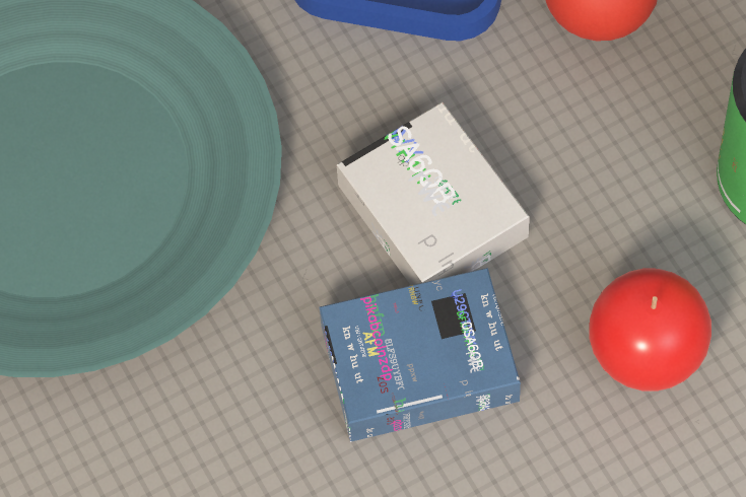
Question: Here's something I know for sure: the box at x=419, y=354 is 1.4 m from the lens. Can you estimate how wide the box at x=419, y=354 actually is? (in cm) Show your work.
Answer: Depth = 140.0 cm (as stated)
Endpoints: (333, 374), (505, 333)
Apparent span = sqrt((505 - 333)^2 + (374 - 333)^2) = 177 px
Focal length: about 2820 px
Real span = depth * apparent span / focal length = 140.0 * 177 / 2820 = 8.8 cm
